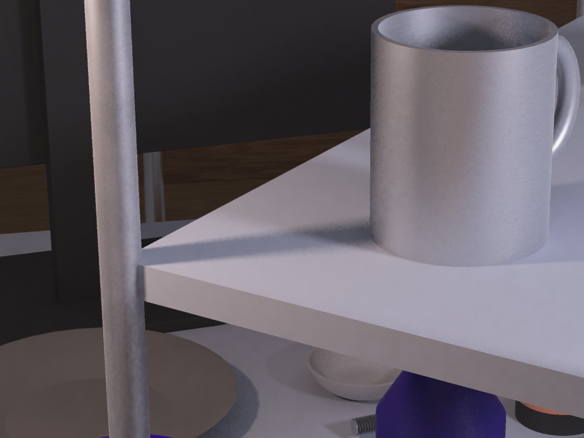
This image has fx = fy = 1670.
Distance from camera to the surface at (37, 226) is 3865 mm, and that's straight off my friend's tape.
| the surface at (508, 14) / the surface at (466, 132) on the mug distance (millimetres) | 92 |
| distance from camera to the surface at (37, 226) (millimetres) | 3865 |
